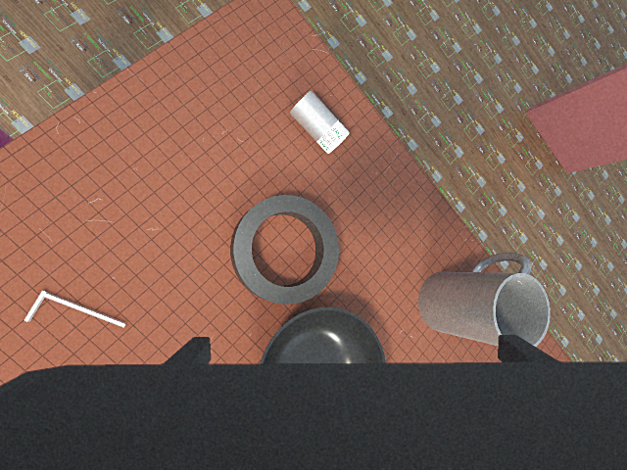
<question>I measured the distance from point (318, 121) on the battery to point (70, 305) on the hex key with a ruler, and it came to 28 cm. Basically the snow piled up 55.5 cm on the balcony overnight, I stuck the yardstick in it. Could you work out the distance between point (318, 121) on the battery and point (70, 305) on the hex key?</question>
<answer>According to the information above, 28 cm.</answer>
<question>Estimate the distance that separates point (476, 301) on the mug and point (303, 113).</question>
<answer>I get 25.1 cm.</answer>
